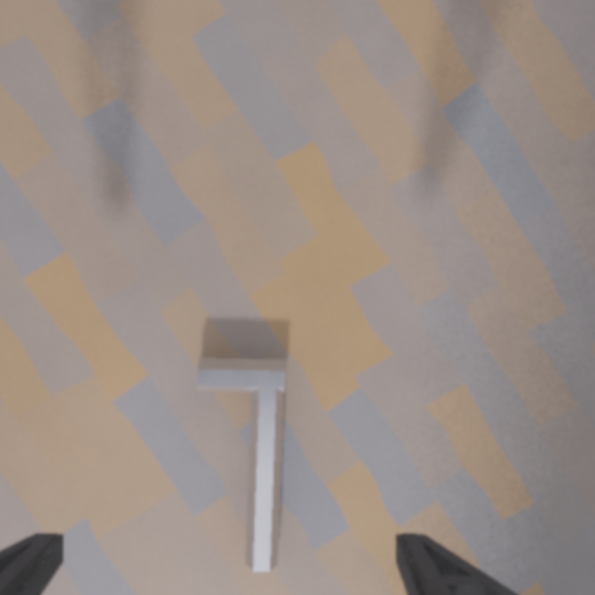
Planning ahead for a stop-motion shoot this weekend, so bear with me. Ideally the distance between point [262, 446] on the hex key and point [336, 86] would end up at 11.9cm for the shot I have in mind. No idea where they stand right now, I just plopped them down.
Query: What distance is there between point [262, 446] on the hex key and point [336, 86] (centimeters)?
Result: 9.3cm
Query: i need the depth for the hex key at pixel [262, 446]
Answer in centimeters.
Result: 17.5cm
